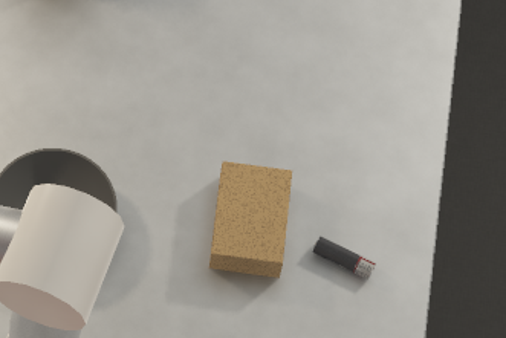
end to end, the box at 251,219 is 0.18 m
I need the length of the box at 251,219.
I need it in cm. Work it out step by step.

Real span ≈ 18.0 cm (from the question)
No estimate is needed, so the answer is 18.0 cm.
